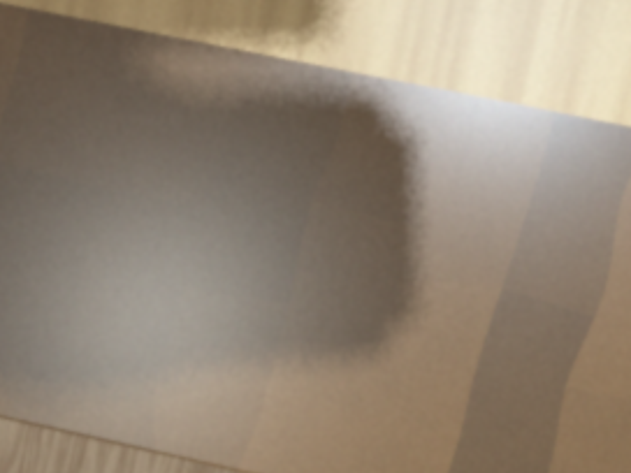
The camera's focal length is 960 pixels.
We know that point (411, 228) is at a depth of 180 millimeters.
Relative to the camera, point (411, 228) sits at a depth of 180 millimeters.
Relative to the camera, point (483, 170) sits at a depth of 176 millimeters.
